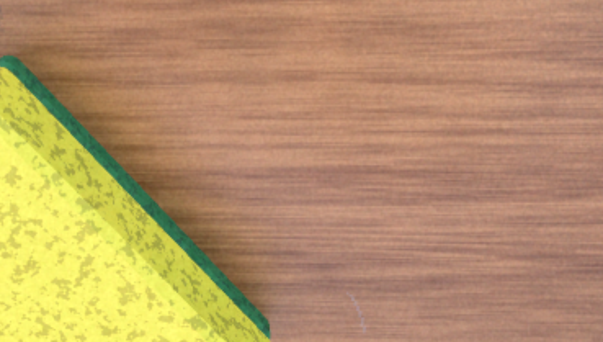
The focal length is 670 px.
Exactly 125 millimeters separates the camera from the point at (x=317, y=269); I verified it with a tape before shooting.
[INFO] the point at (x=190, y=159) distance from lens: 112 millimeters
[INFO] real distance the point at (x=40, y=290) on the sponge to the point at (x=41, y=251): 7 millimeters
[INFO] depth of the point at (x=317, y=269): 125 millimeters
